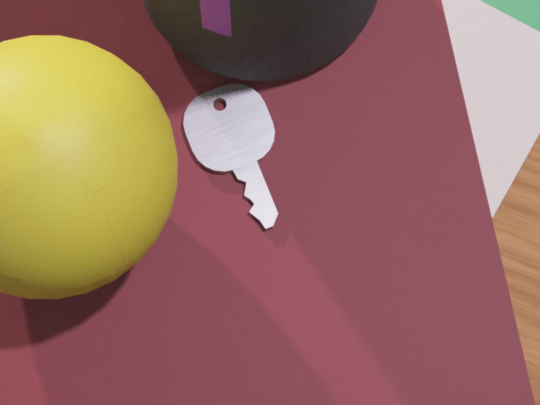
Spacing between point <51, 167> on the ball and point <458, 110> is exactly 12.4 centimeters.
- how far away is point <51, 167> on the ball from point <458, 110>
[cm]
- I'll go with the given 12.4 centimeters.
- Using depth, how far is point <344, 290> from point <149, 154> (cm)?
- I get 7.4 centimeters.
